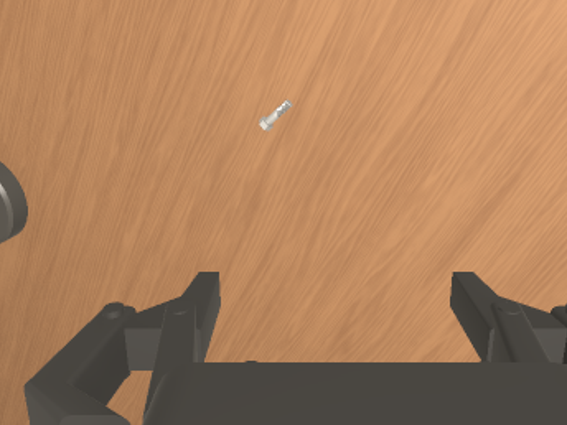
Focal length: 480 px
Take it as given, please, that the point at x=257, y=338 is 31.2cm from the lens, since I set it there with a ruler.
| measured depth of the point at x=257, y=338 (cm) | 31.2 |
